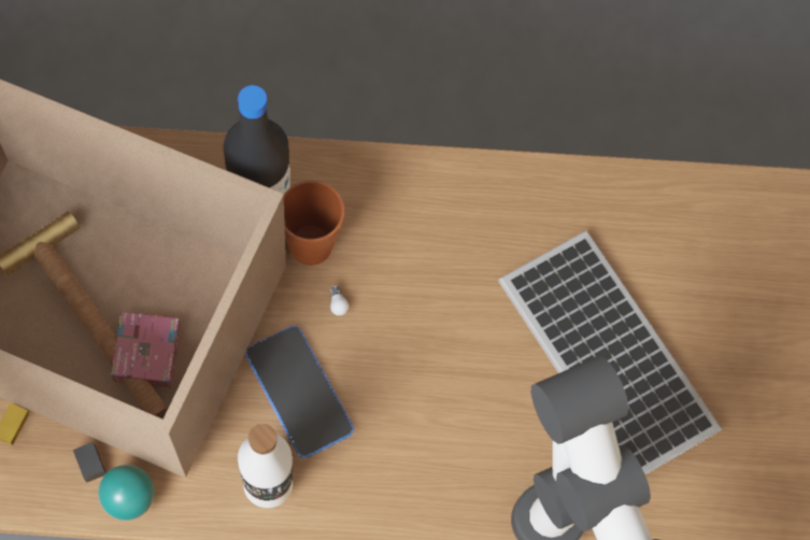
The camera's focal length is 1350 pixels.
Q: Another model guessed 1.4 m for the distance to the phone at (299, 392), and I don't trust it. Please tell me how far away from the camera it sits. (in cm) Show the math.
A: Actual size: about 15.9 cm
Endpoints: (270, 335), (328, 447)
Apparent size = sqrt((328 - 270)^2 + (447 - 335)^2) = 126 px
Depth = focal length * actual size / apparent size = 1350 * 15.9 / 126 = 170.4 cm
